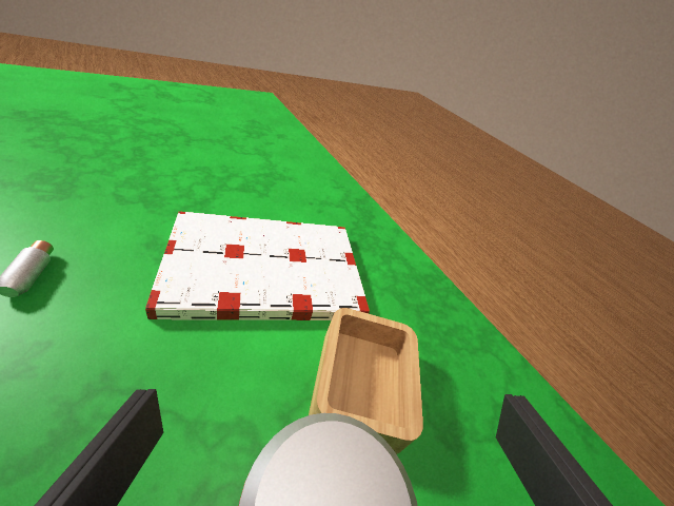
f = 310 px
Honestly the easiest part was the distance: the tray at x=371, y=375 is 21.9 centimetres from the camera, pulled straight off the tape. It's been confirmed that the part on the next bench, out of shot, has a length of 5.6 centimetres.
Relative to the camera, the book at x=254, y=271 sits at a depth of 25.1 centimetres.
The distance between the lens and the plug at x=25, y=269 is 20.1 centimetres.
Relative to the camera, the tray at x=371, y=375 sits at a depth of 21.9 centimetres.
